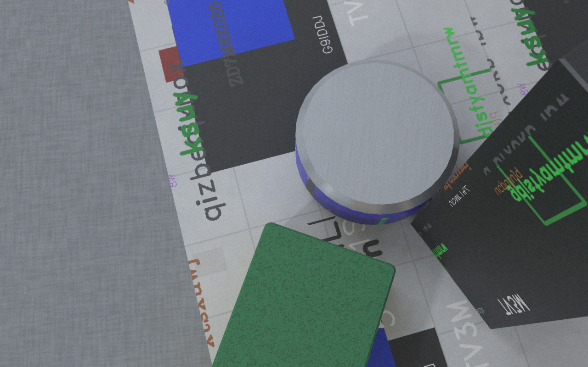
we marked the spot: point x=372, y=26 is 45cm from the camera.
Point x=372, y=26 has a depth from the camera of 45cm.
